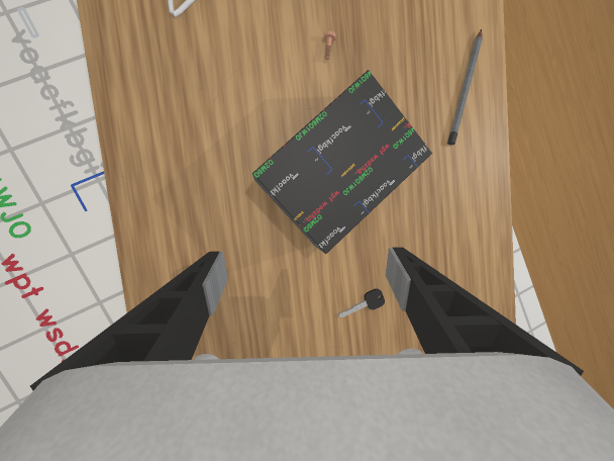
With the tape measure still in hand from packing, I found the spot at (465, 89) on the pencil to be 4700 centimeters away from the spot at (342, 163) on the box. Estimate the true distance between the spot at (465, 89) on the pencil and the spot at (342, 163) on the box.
It looks closer to 18.1 centimeters, so I'd double-check that 4700 centimeters.
